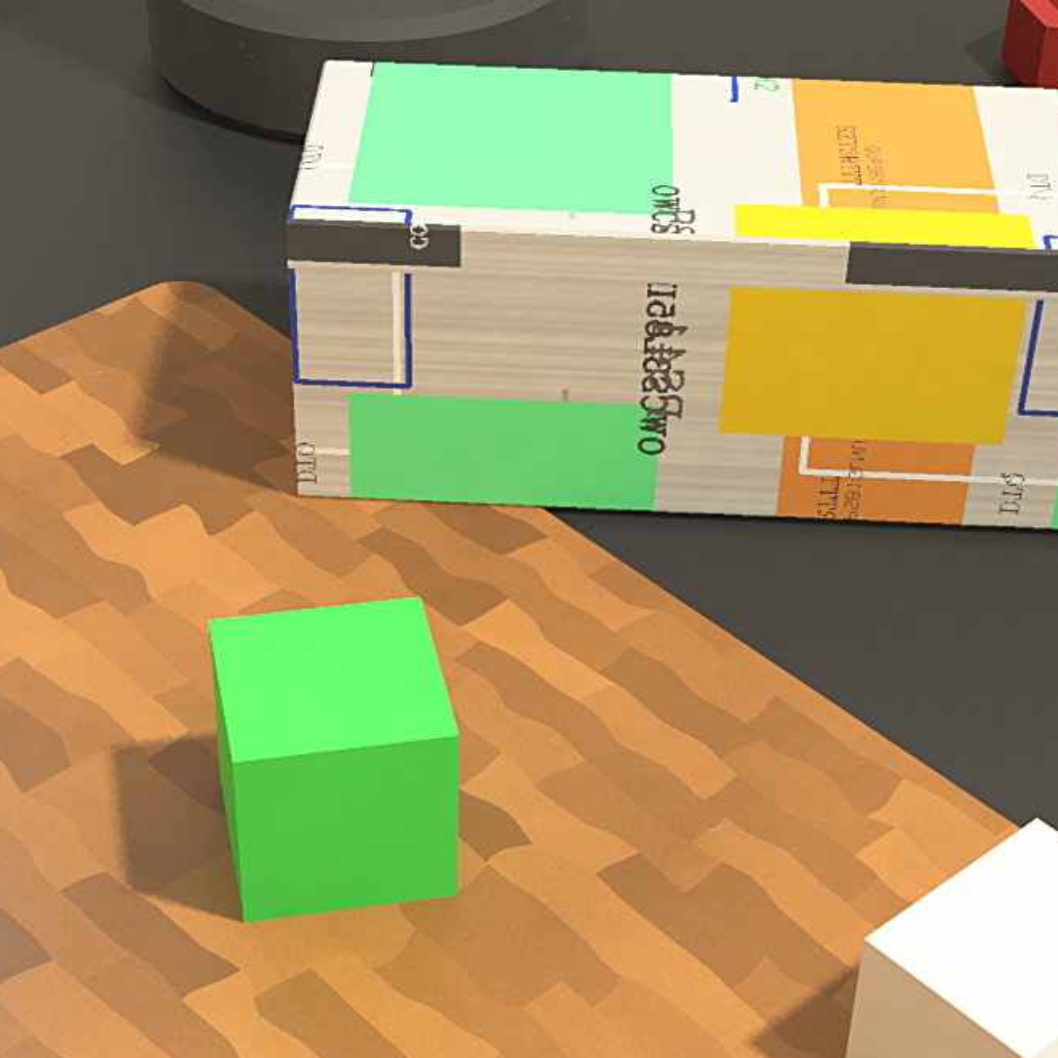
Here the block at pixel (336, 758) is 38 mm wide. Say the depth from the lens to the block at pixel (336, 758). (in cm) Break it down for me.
True size ≈ 3.8 cm (given)
Edges: (221, 772), (458, 746)
Size in the image = √((458 − 221)² + (772 − 746)²) = 238 px
Focal length ≈ 2460 px
Depth = focal length × true size / size in the image = 2460 × 3.8 / 238 = 39.3 cm
